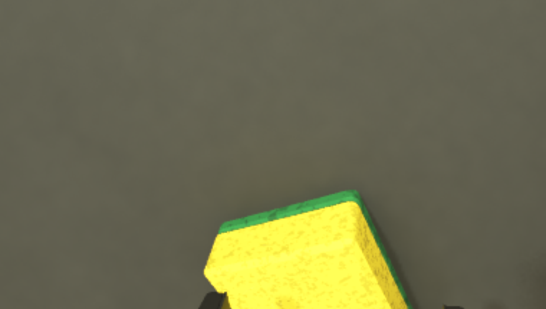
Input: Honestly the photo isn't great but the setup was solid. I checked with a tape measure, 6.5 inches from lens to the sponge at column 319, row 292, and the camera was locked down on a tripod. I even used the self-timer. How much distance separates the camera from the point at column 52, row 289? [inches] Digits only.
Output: 9.9
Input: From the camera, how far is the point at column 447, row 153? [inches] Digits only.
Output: 6.2
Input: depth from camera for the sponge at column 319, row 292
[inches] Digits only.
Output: 6.5
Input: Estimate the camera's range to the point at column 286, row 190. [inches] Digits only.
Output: 7
